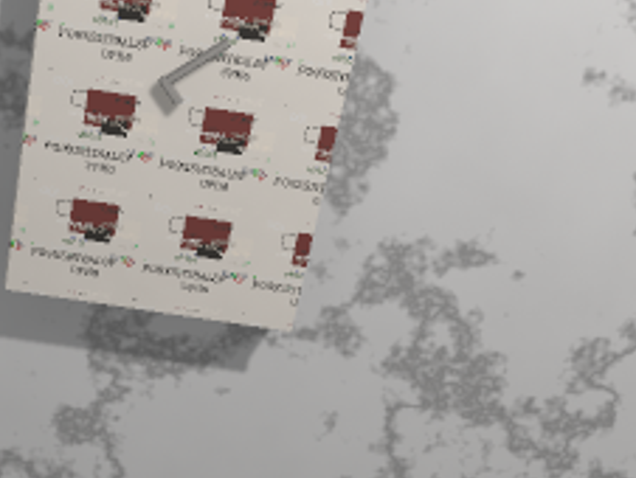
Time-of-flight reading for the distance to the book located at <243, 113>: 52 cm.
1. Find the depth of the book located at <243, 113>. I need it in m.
0.52 metres
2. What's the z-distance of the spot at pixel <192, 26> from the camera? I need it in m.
about 0.493 metres
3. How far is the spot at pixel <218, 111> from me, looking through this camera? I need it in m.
about 0.517 metres
